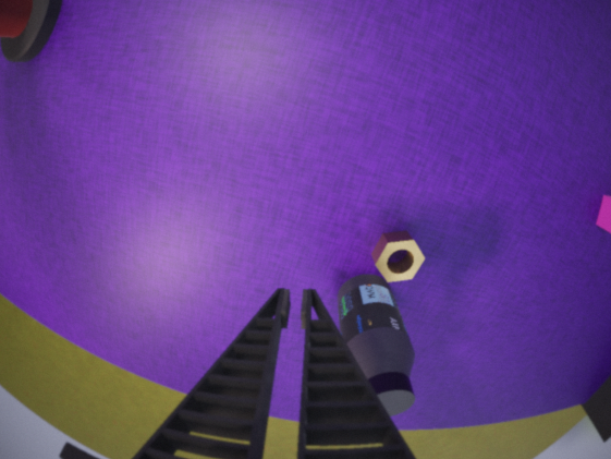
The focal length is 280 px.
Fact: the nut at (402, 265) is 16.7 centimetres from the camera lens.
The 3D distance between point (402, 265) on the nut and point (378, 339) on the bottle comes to 5.8 centimetres.
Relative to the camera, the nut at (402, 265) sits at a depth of 16.7 centimetres.
